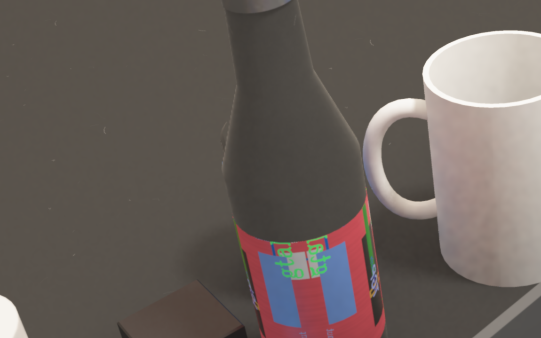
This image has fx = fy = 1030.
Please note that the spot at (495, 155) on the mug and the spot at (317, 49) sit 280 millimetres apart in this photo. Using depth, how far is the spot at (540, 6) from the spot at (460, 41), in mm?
247
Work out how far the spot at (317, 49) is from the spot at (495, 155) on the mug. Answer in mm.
280
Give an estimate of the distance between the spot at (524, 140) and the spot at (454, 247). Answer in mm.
72
